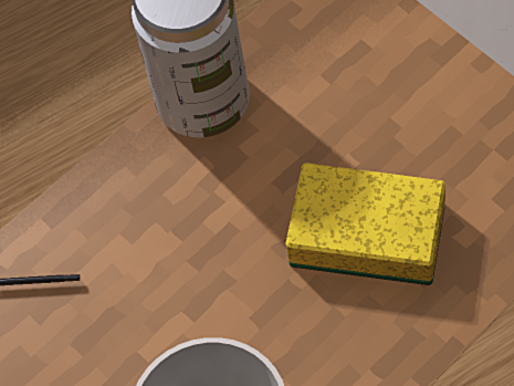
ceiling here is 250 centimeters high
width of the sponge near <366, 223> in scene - 7 centimeters
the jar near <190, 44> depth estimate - 113 centimeters
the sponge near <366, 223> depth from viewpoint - 116 centimeters
